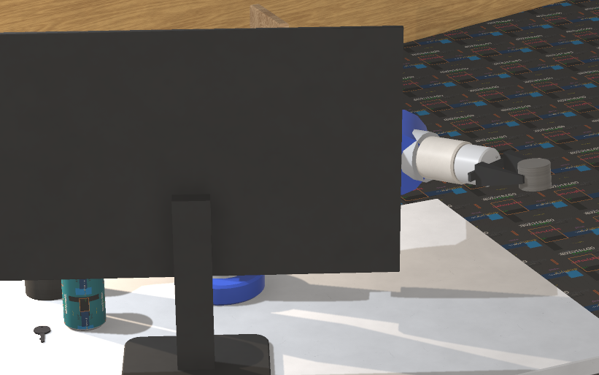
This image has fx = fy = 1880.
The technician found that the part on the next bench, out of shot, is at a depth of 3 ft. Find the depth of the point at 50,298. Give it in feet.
Around 10 ft.
